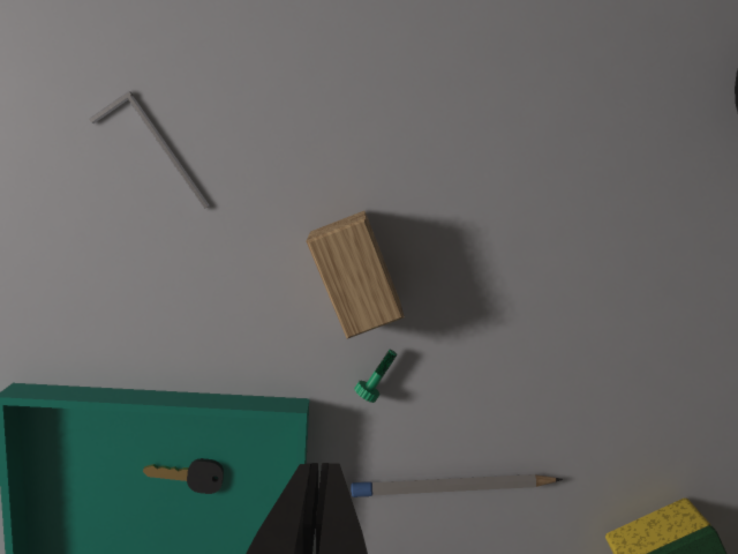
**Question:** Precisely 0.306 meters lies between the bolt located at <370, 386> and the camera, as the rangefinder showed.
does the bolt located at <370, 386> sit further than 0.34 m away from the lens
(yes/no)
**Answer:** No

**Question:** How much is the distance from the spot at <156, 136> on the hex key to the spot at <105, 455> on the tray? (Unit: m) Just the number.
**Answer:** 0.158

